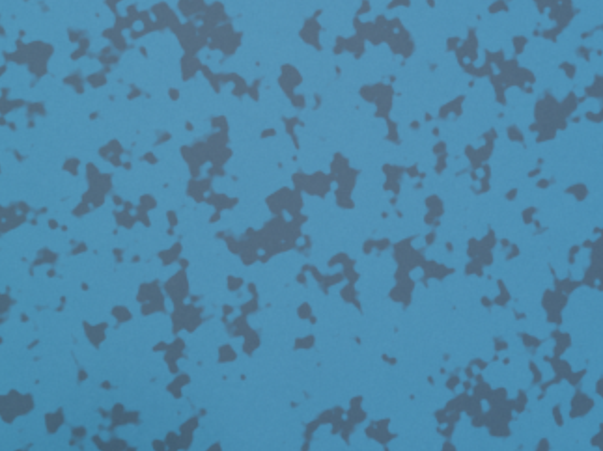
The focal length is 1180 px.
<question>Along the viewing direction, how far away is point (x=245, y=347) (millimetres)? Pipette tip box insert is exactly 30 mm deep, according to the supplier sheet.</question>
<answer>That's 194 mm.</answer>
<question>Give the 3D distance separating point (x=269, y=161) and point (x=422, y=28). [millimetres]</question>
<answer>My estimate is 35 mm.</answer>
